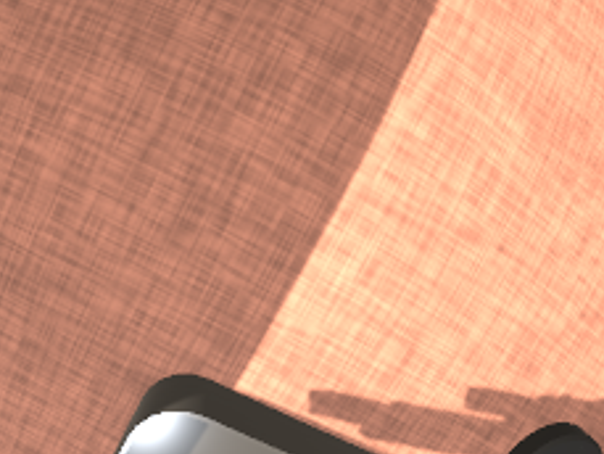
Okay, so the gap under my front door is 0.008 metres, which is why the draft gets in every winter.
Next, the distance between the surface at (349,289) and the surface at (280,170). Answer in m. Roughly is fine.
approx. 0.07 metres
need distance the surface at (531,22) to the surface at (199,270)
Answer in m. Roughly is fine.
approx. 0.24 metres
